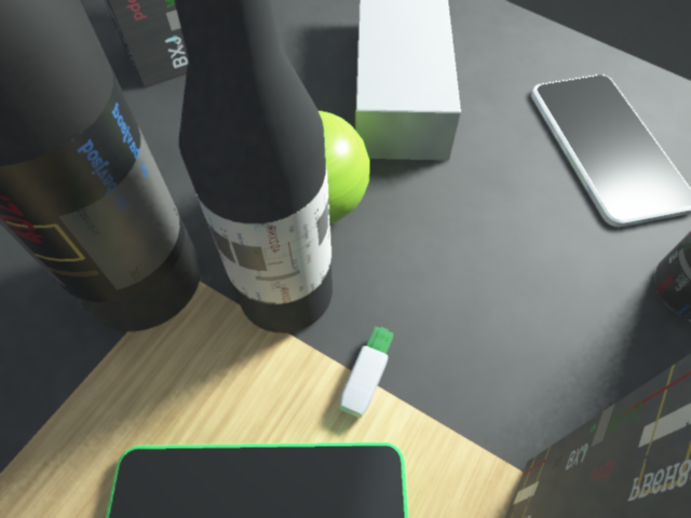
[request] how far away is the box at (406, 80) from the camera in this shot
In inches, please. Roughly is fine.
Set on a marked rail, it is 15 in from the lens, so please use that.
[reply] 15
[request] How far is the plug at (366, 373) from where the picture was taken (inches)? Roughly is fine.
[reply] 12
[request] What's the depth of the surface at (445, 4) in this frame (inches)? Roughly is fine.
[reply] 17
